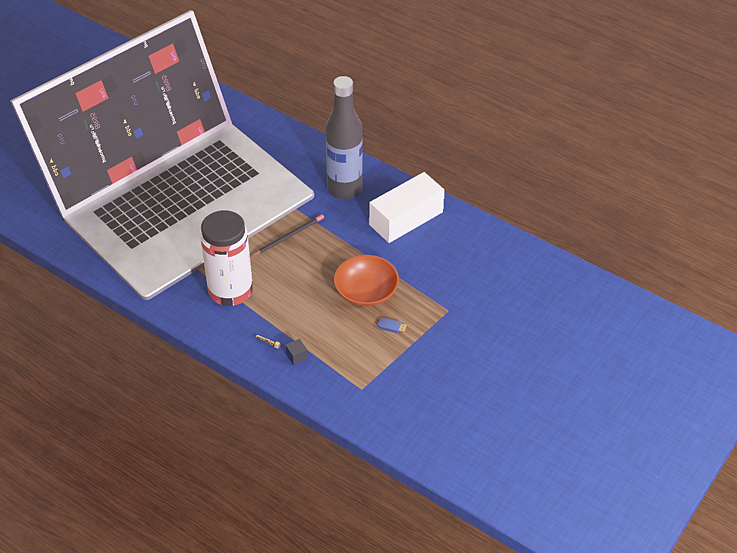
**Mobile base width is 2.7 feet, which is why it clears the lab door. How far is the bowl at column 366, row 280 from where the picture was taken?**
Roughly 6.6 feet.

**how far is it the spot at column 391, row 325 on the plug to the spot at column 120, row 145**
Somewhere around 1.9 feet.

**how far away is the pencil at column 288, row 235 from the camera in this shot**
Approximately 6.8 feet.

